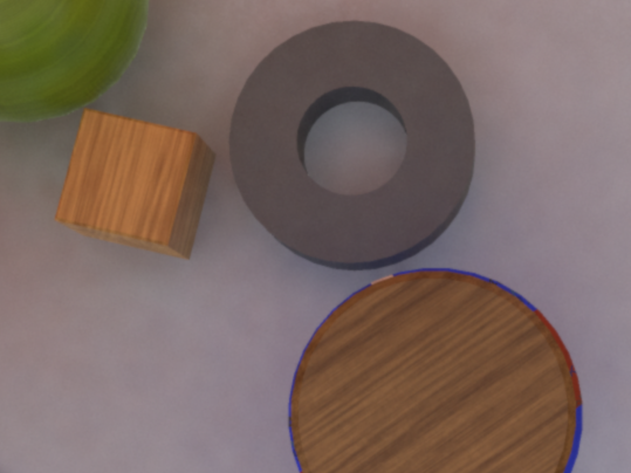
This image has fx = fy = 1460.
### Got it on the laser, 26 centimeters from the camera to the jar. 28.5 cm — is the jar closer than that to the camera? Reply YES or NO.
YES.

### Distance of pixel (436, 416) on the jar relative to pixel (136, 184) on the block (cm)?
Straight line: 10.1 cm.

